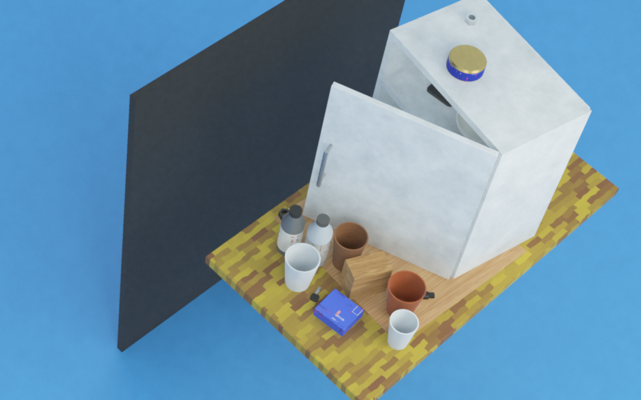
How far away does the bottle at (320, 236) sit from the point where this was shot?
3.14 m
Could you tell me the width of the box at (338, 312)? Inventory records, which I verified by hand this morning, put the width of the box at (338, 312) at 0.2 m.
0.2 m
